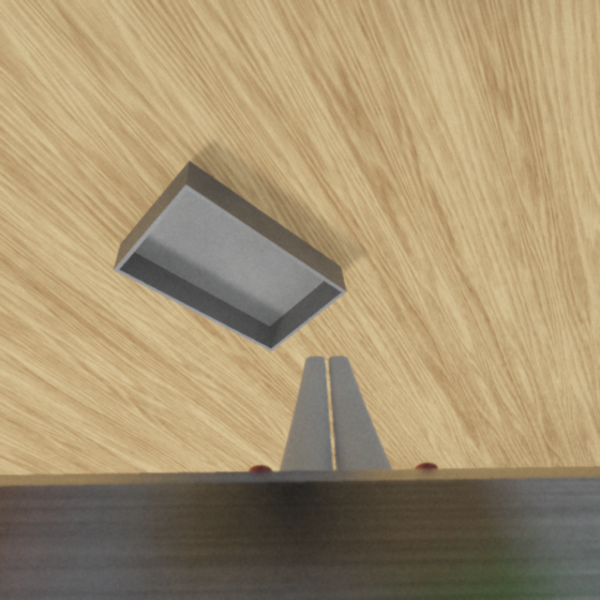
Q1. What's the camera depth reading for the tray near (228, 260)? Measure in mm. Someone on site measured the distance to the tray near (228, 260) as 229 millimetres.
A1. 229 millimetres

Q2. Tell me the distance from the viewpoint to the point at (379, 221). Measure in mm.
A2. around 224 millimetres

